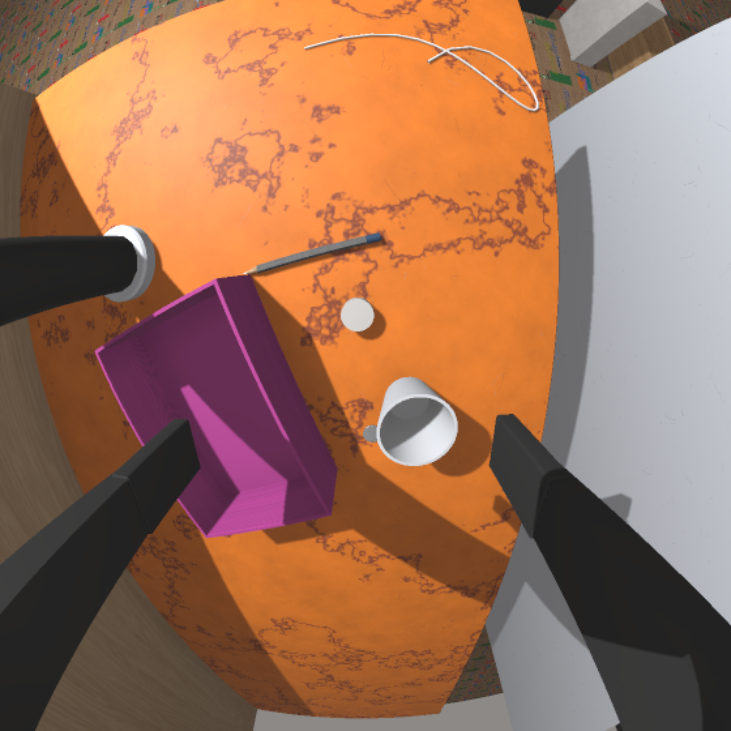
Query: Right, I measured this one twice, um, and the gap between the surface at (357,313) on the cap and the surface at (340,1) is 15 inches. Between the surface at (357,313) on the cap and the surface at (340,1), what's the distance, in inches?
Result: 15
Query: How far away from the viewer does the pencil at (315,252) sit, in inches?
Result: 11.9
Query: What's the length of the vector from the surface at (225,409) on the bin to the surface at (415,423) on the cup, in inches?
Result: 8.5
